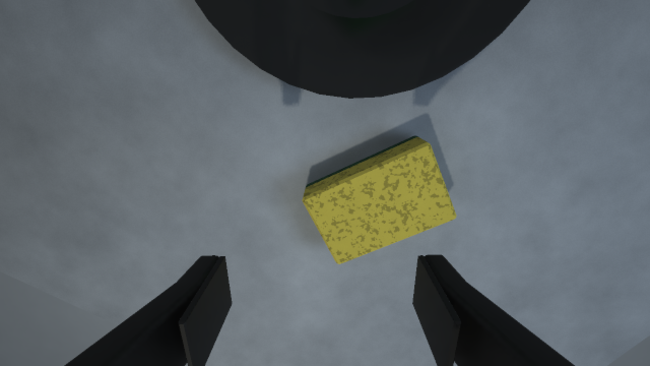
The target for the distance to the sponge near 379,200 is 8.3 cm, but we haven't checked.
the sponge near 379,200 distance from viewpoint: 20.4 cm
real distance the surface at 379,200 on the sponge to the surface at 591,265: 21.7 cm
